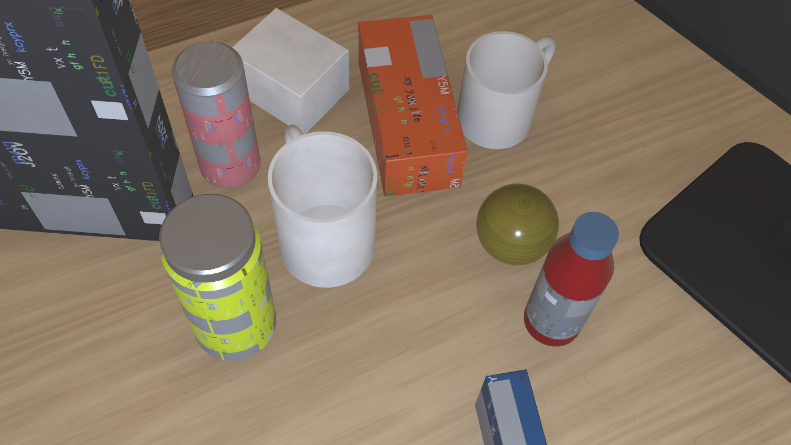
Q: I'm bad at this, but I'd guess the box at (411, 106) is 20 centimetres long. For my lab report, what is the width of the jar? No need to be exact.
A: roughly 6 centimetres
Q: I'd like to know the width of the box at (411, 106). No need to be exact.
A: roughly 7 centimetres
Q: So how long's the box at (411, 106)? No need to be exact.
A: roughly 16 centimetres
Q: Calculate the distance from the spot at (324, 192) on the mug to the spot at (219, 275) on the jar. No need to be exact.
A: roughly 19 centimetres
